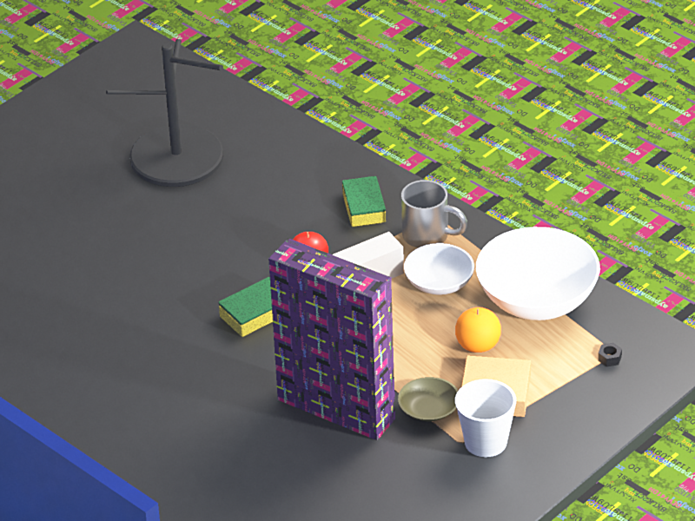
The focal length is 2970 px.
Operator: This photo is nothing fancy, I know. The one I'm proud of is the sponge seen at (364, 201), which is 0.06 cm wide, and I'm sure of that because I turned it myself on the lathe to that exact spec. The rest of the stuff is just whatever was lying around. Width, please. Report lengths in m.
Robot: Roughly 0.06 m. The 0.06 cm figure must have the wrong number or unit.
